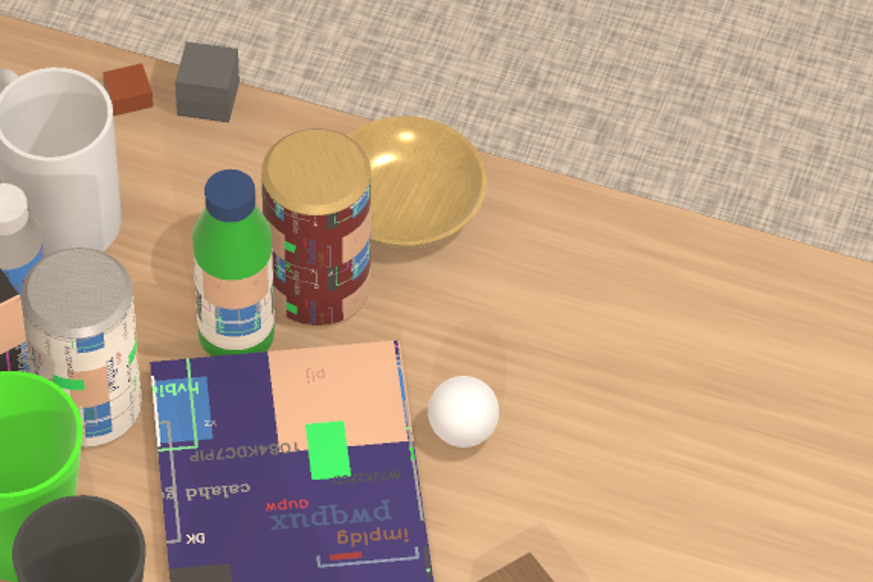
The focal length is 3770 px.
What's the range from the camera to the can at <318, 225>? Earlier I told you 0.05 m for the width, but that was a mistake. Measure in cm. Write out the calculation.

Actual size ≈ 6.1 cm
Edges: (270, 226), (370, 226)
Size in the image = 370 - 270 = 100 px
Distance from the camera = focal length · actual size / size in the image = 3770 · 6.1 / 100 = 230.0 cm
